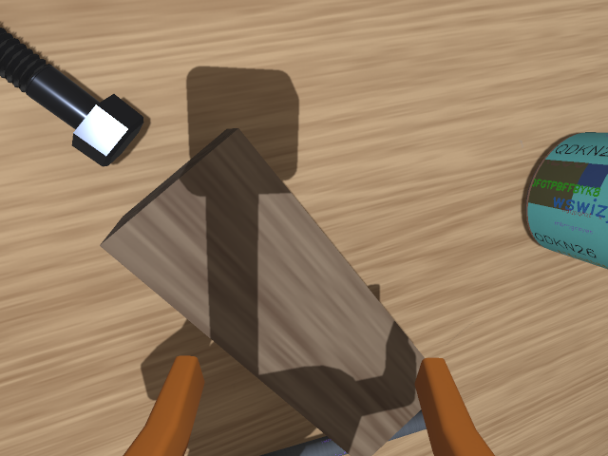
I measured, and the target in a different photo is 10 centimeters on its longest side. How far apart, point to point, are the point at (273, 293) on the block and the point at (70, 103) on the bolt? 8.5 centimeters
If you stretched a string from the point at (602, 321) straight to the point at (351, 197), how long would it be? 21.6 centimeters
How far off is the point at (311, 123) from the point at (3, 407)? 16.5 centimeters
